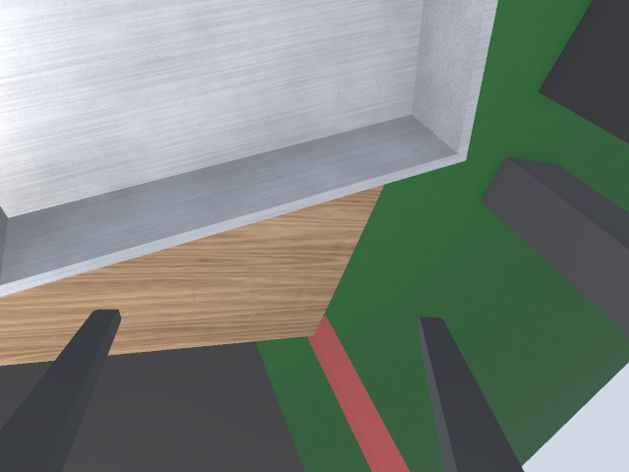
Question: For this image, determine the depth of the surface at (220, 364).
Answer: 529 millimetres

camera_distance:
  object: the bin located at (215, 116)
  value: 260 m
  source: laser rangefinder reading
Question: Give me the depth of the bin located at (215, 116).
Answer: Roughly 255 millimetres. The 260 m figure must have the wrong number or unit.

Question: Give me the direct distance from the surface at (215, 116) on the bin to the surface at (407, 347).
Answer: 2189 millimetres

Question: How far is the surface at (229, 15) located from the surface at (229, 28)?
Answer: 6 millimetres

